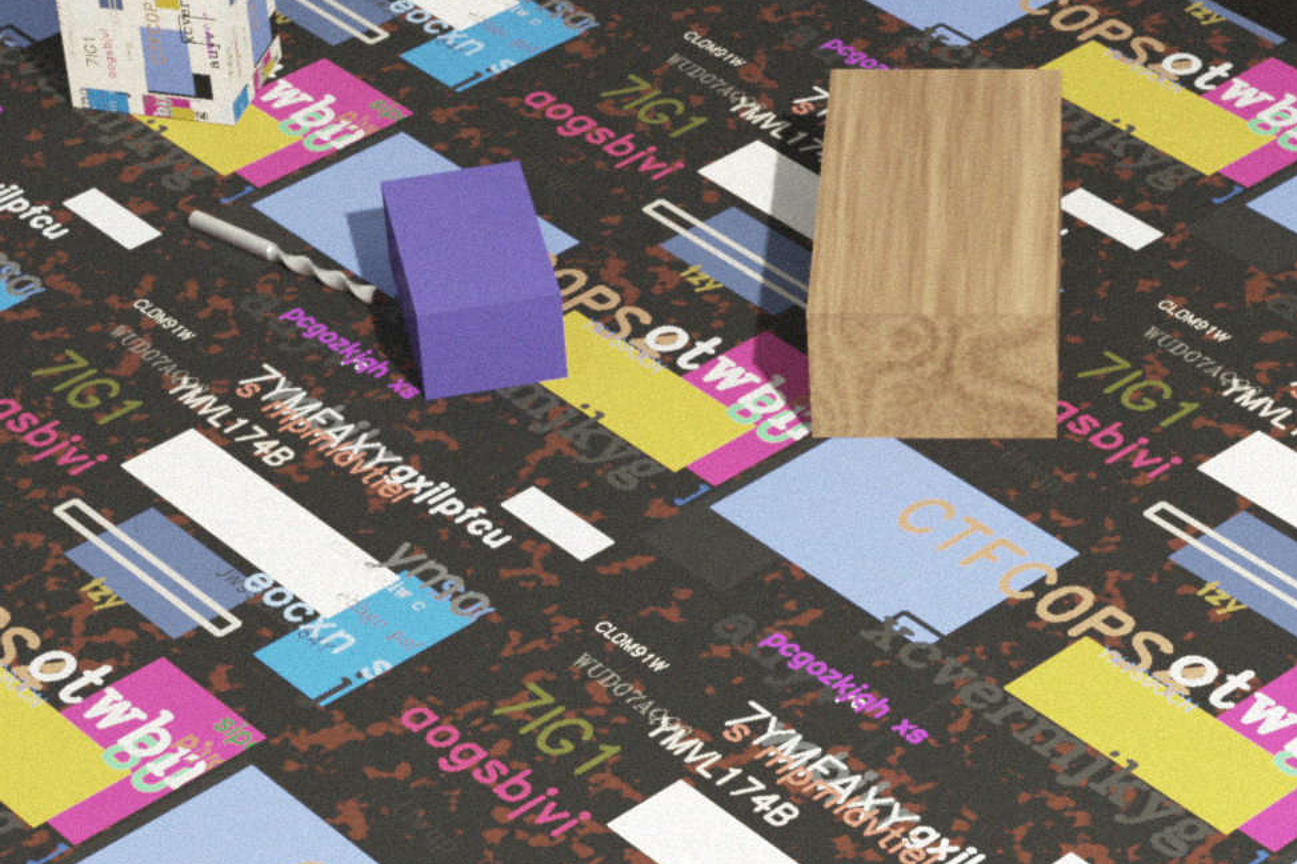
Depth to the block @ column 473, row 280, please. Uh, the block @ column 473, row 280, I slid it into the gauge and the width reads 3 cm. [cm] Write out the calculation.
Real size ≈ 3.0 cm (from the question)
Edges: (398, 291), (552, 267)
Size in pixels = √((552 - 398)² + (291 - 267)²) = 156 px
Focal length ≈ 4520 px
Depth = focal length · real size / size in pixels = 4520 · 3.0 / 156 = 86.9 cm
